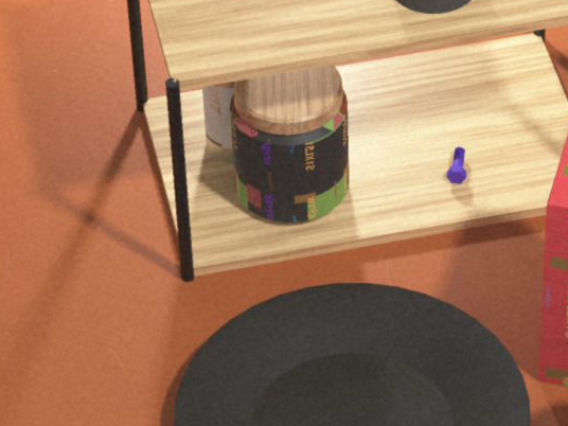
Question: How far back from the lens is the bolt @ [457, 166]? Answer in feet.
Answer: 6.9 ft

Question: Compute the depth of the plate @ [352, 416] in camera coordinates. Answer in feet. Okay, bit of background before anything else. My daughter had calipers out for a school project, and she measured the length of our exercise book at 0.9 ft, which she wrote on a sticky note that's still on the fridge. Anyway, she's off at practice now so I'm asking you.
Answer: 6.5 ft

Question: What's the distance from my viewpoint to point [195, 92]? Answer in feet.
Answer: 7.2 ft

